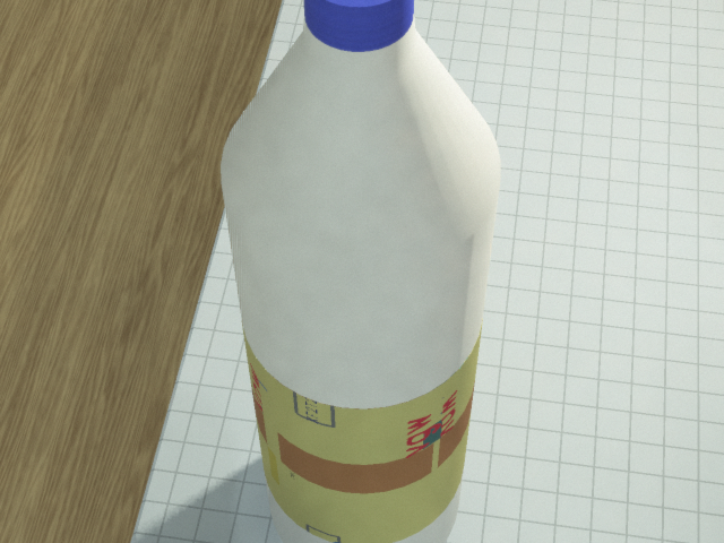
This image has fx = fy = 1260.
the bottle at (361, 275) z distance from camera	37 centimeters
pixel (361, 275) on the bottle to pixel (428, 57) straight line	7 centimeters
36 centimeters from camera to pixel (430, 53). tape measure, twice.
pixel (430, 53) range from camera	36 centimeters
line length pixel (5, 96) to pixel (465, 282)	144 centimeters
